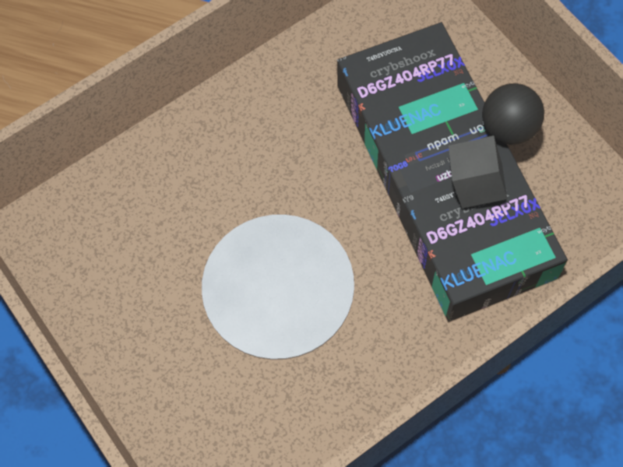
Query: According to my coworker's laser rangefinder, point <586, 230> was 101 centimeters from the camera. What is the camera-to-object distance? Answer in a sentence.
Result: The depth is 101 centimeters.
